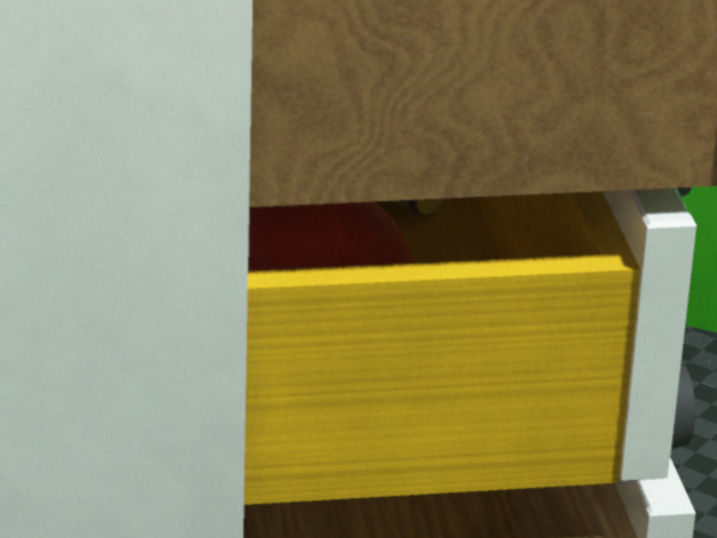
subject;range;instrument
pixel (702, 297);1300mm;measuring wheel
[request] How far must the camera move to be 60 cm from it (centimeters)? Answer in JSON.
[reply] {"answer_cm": 70}
